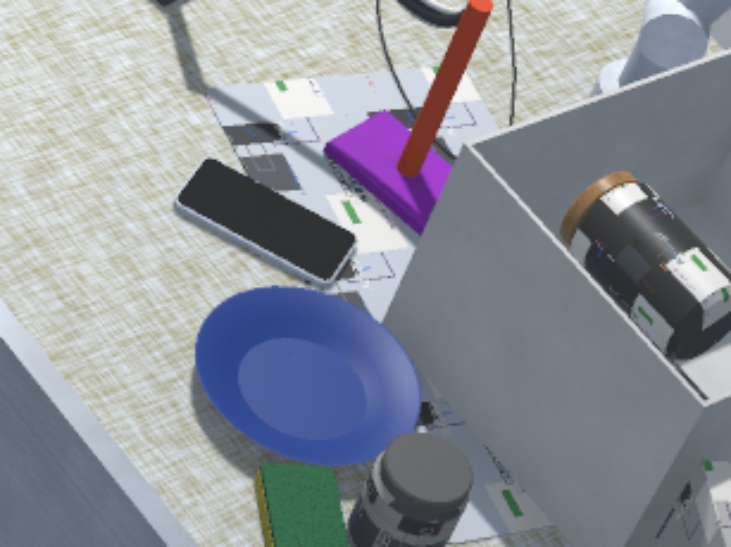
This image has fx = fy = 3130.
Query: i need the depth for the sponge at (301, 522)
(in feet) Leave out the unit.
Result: 8
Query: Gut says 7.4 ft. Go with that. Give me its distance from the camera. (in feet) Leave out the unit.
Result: 8
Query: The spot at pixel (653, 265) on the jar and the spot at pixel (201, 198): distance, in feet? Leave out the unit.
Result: 1.3
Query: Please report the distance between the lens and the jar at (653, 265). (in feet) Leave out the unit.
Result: 8.2
